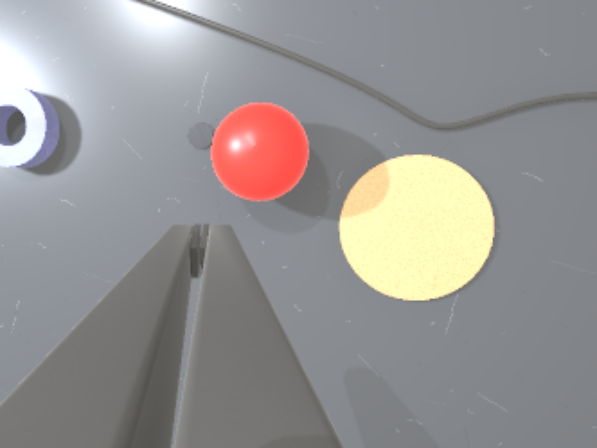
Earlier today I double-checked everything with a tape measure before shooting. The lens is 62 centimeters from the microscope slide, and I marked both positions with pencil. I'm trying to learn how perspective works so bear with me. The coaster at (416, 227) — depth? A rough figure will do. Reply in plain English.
Relative to the camera, the coaster at (416, 227) sits at a depth of 31 centimeters.

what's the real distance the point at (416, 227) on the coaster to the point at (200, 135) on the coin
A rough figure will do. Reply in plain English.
The 3D distance between the point at (416, 227) on the coaster and the point at (200, 135) on the coin comes to 17 centimeters.

